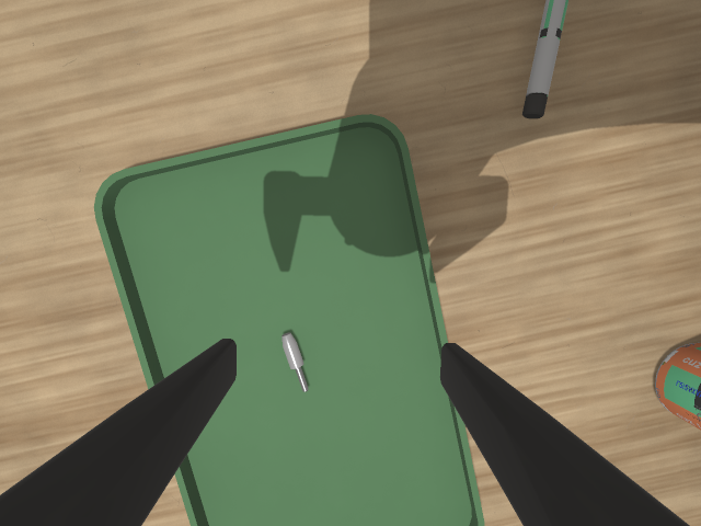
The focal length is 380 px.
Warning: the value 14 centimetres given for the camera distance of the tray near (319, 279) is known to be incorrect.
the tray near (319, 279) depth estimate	24.5 centimetres
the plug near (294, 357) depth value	24.2 centimetres
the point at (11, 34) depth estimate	22.6 centimetres
